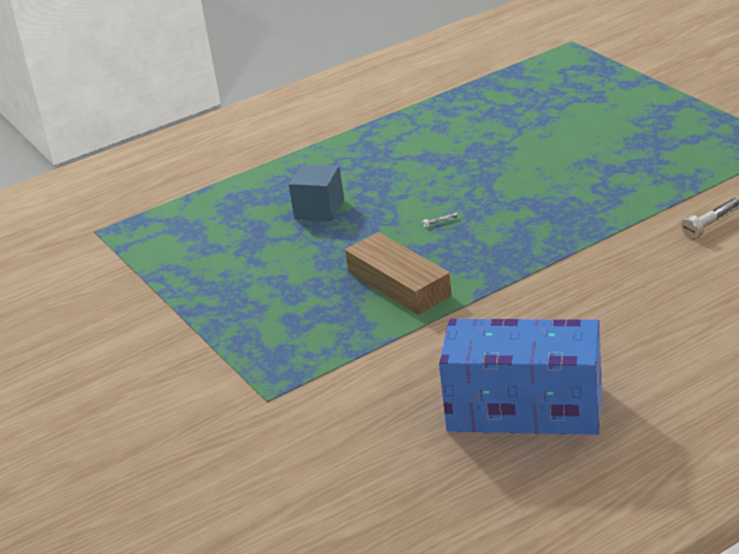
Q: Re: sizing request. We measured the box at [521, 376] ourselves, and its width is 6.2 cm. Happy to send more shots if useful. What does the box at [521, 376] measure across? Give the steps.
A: Actual size ≈ 6.2 cm (as stated)
No estimate is needed, so the answer is 6.2 cm.
